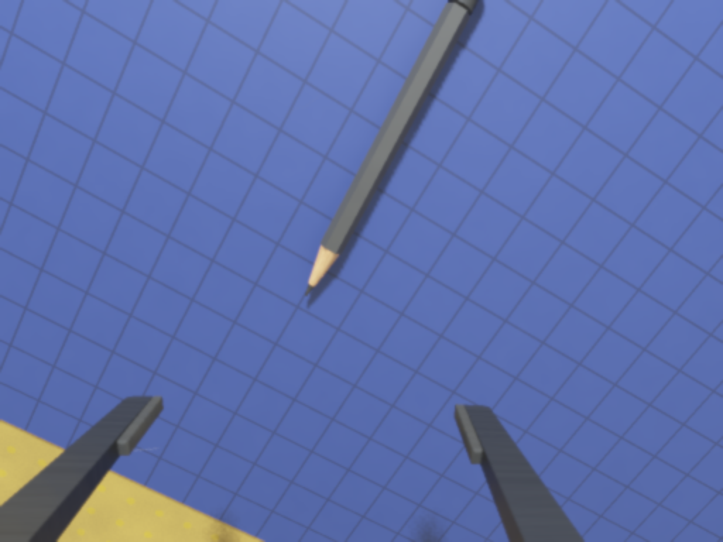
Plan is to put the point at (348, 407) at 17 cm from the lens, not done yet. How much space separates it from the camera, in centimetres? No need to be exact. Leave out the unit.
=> 18
